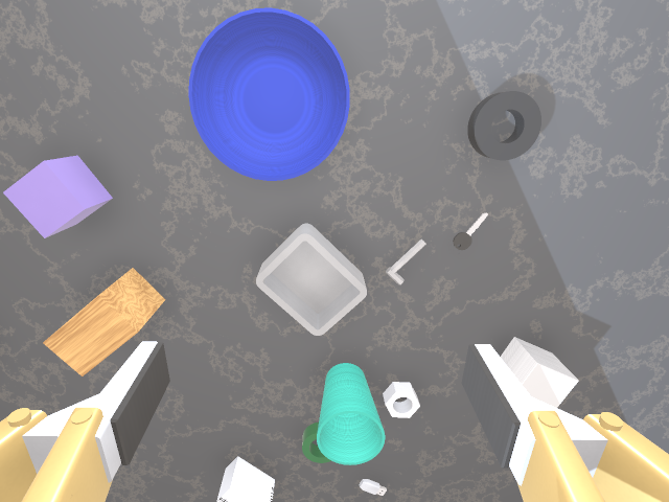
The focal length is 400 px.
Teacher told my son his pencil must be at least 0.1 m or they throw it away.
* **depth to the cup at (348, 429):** 0.464 m.
